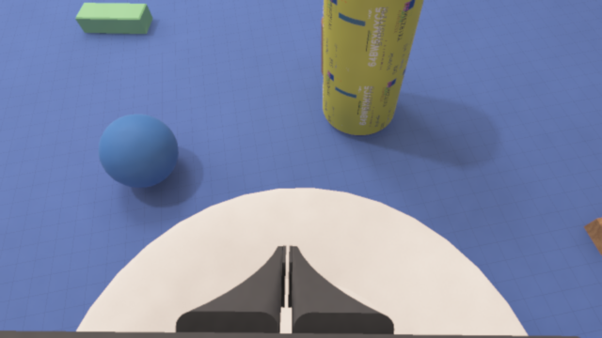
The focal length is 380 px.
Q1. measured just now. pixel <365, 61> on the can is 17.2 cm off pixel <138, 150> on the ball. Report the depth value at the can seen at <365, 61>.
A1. About 25.4 cm.

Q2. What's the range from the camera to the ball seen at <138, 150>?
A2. About 27.4 cm.

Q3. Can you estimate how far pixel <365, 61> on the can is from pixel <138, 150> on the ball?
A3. 17.2 cm.

